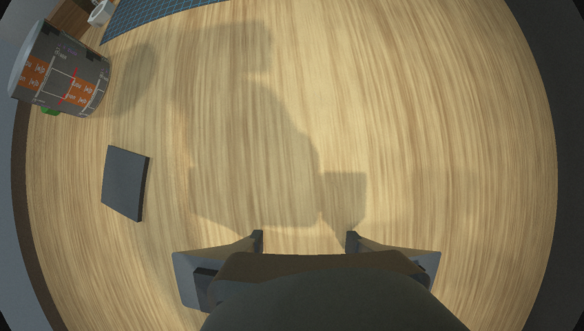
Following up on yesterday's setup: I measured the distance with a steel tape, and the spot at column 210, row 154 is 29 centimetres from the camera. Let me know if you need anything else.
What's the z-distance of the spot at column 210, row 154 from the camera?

Depth: 29 centimetres.

